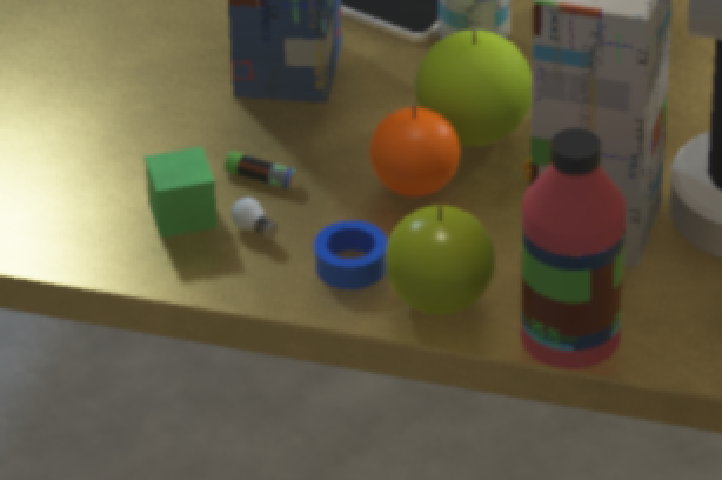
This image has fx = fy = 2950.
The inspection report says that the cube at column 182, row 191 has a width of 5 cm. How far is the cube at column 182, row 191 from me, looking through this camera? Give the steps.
Physical size ≈ 5.0 cm (your figure)
Edges: (148, 197), (213, 186)
Apparent size = √((213 - 148)² + (197 - 186)²) = 66 px
Distance from the camera = focal length · physical size / apparent size = 2950 · 5.0 / 66 = 223.5 cm
